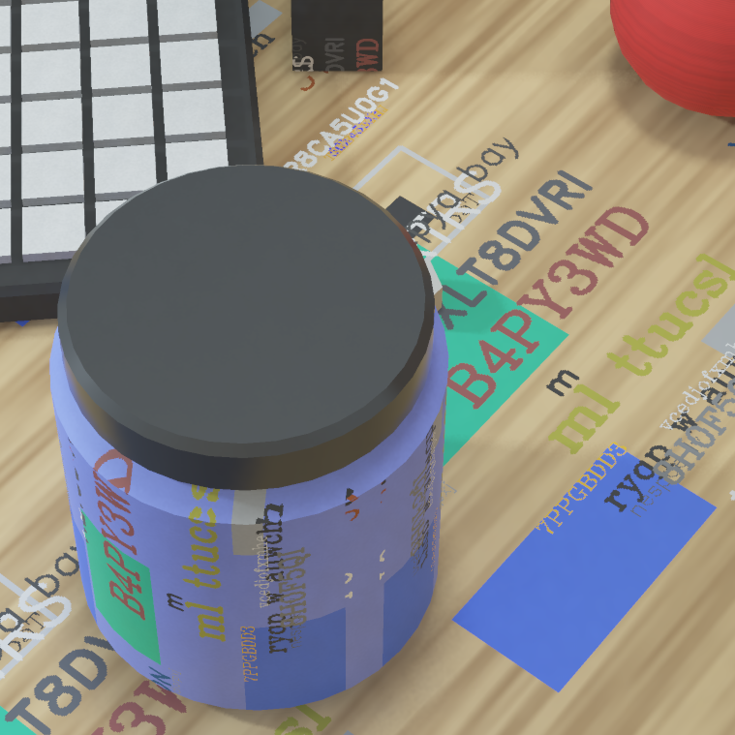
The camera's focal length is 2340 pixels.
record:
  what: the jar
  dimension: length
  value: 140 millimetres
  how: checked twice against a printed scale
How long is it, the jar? 140 millimetres
